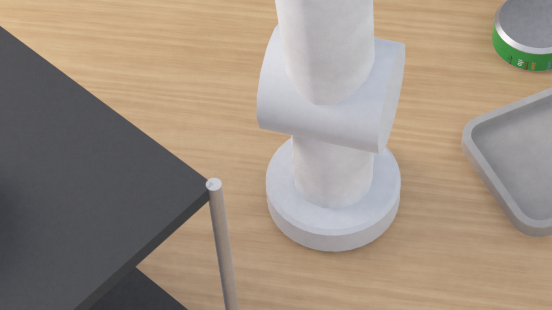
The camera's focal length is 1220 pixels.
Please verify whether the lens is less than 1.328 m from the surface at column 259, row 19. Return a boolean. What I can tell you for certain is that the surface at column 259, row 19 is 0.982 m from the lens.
true
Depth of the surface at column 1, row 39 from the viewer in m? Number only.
0.712
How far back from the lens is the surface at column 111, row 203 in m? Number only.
0.639
